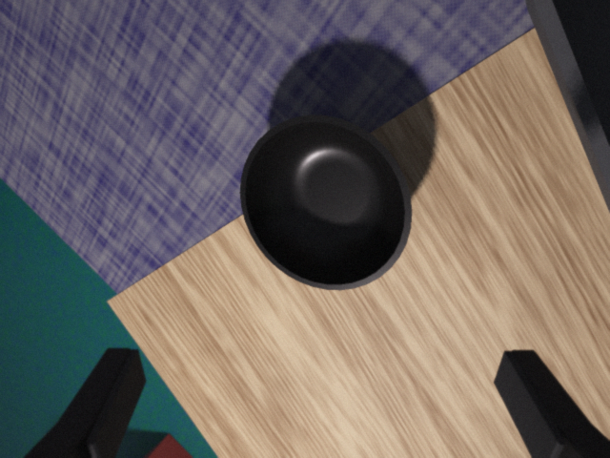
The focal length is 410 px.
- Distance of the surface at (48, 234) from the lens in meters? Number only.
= 1.449
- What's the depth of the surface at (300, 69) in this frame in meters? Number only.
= 0.197
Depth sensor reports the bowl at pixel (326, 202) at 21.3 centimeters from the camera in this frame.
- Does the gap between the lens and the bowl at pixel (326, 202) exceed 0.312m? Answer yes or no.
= no
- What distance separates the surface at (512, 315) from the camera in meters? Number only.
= 0.199
